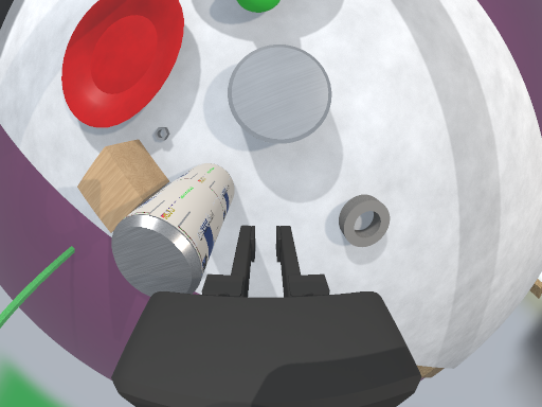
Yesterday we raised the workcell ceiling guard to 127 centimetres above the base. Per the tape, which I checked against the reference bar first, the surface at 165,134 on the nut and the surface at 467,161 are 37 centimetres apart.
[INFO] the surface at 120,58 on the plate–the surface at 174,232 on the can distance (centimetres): 22
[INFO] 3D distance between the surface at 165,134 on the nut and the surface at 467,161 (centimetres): 37
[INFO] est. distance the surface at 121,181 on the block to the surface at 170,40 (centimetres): 14
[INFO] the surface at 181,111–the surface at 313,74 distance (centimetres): 13
